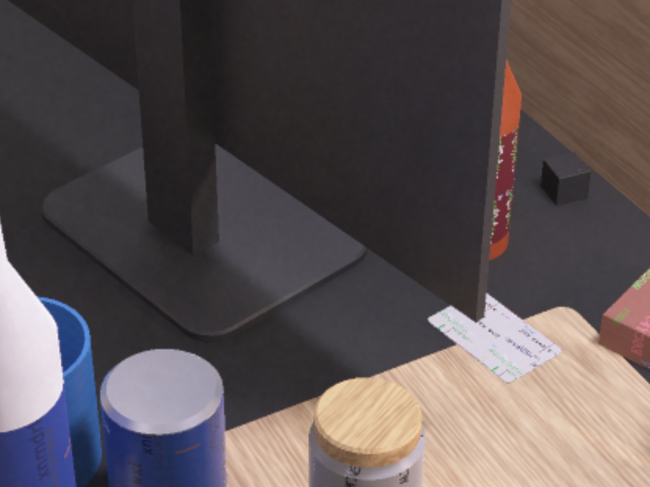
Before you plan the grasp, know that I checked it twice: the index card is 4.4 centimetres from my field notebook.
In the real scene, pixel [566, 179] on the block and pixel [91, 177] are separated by 37 centimetres, point to point.
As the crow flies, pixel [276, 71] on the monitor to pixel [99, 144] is 31 centimetres.
